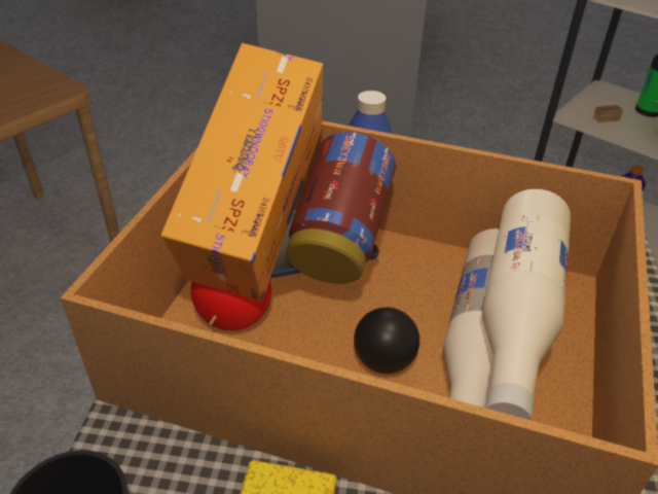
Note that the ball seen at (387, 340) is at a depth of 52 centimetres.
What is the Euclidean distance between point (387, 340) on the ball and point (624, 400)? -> 17.7 centimetres
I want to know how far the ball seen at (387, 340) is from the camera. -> 52 centimetres
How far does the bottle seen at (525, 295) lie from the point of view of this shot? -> 46.9 centimetres
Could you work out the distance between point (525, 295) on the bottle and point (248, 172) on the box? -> 22 centimetres
